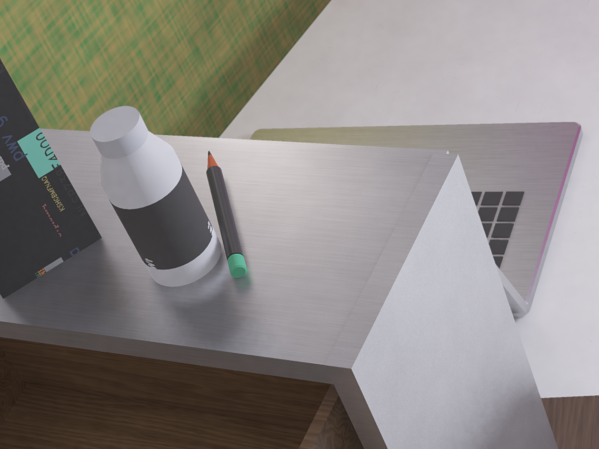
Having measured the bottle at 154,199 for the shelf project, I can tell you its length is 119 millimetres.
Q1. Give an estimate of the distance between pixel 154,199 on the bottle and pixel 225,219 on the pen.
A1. 73 millimetres

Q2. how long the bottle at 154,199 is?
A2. 119 millimetres

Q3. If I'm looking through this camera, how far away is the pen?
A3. 957 millimetres

